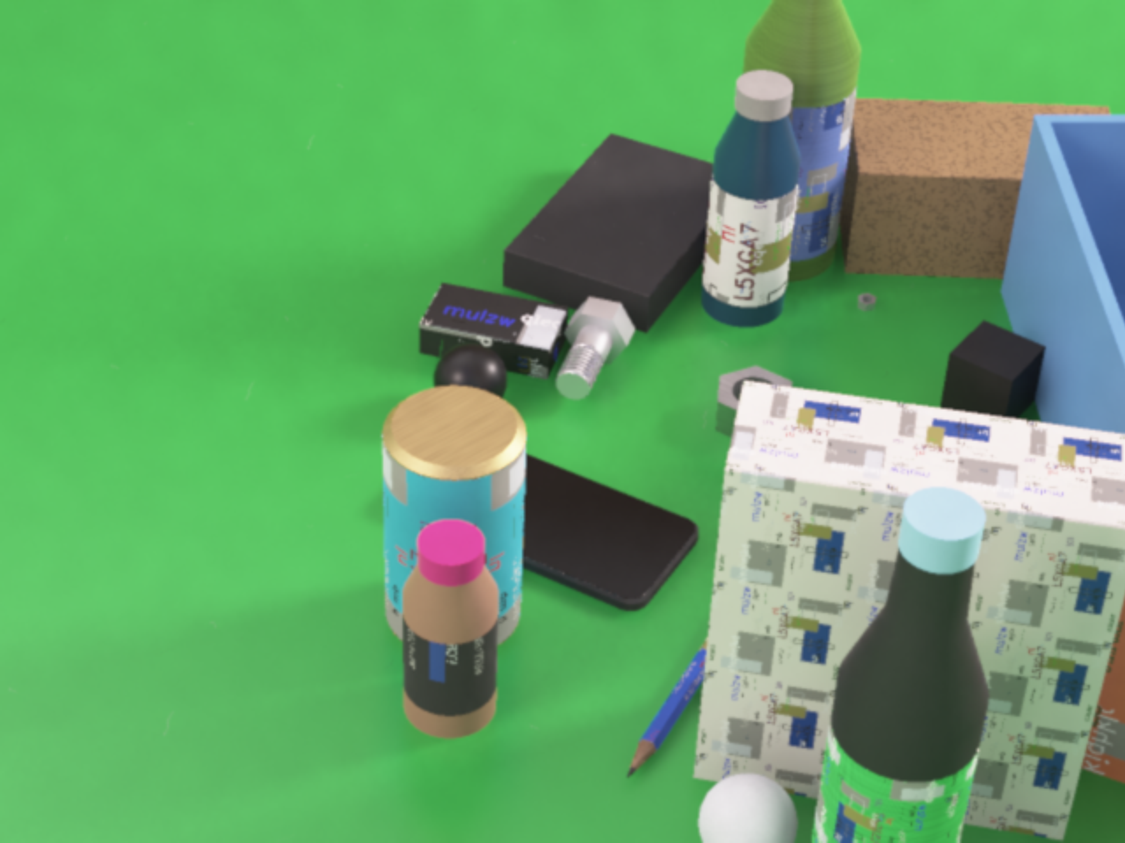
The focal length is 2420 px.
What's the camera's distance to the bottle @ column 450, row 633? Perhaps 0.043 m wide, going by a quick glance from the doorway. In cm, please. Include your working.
Actual size ≈ 4.2 cm
Edges: (403, 628), (496, 628)
Size in the image = 496 - 403 = 93 px
Distance = focal length * actual size / size in the image = 2420 * 4.2 / 93 = 109.3 cm
